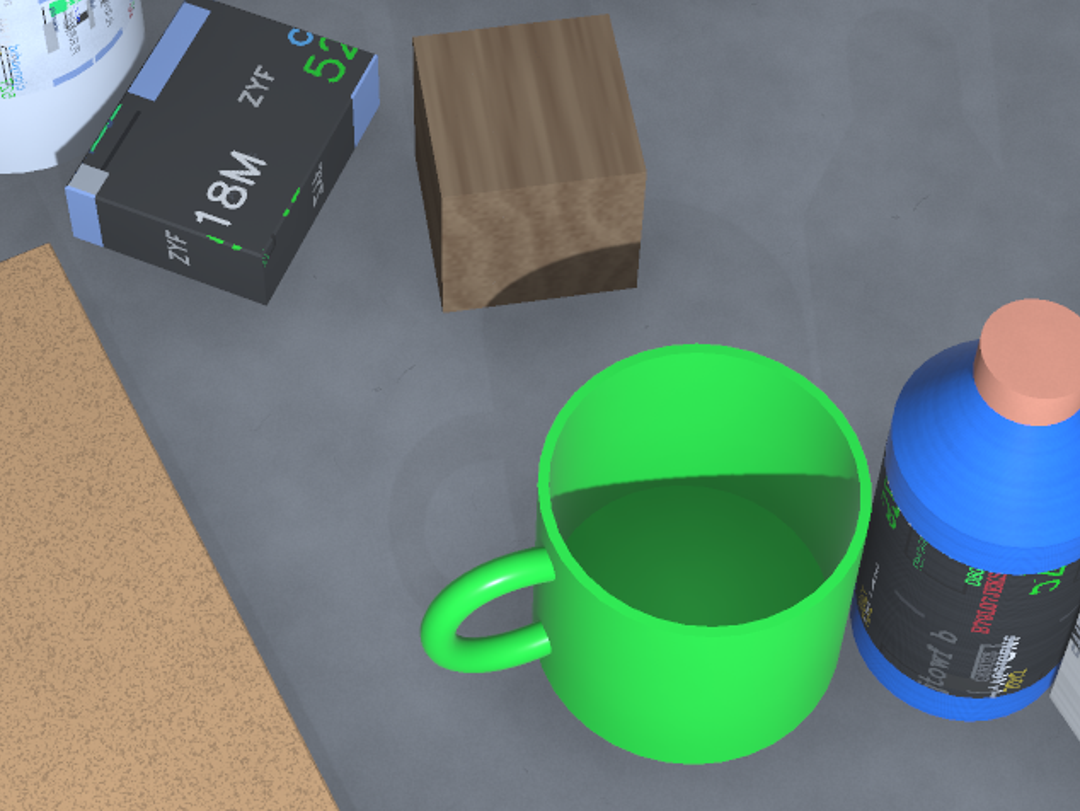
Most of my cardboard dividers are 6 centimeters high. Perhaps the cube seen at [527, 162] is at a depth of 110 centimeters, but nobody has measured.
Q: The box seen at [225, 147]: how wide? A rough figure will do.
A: about 7 centimeters
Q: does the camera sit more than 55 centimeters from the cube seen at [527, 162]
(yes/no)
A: yes
